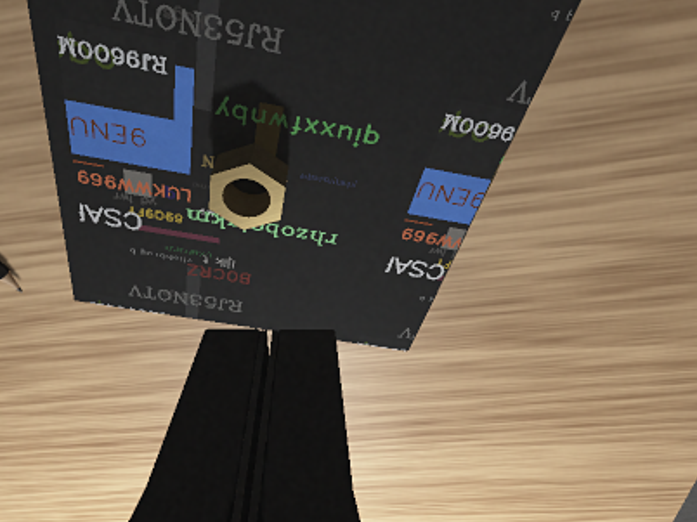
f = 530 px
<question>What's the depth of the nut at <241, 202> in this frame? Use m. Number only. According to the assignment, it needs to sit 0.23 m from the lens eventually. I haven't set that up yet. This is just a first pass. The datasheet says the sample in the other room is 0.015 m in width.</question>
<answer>0.192</answer>
